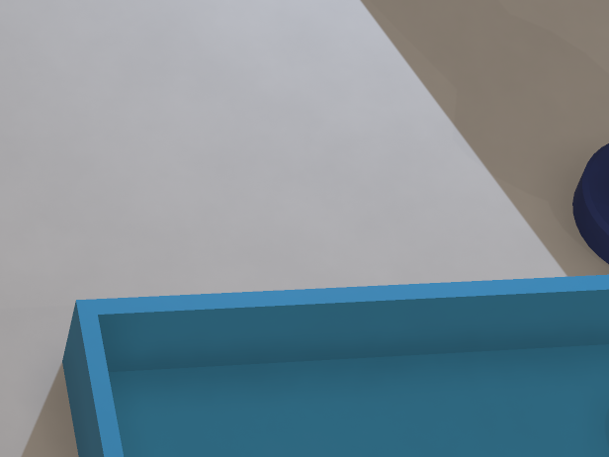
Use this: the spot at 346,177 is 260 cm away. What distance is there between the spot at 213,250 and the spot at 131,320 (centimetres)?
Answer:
19 cm
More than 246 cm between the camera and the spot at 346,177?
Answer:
Yes
